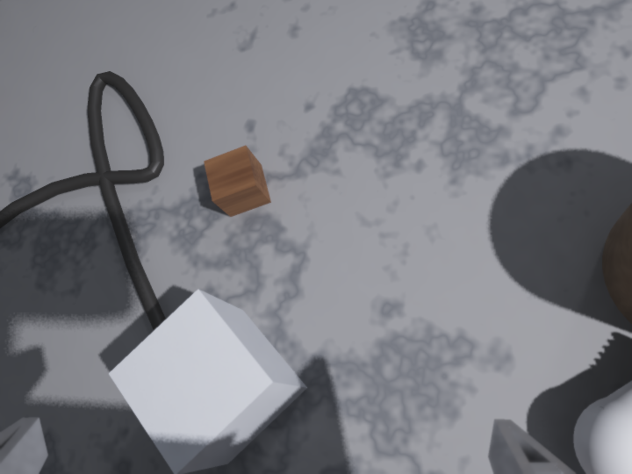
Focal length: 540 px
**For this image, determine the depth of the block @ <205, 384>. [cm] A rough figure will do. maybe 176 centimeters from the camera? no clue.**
Somewhere near 18 centimeters.

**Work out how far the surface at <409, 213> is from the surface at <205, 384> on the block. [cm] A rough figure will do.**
roughly 11 centimeters

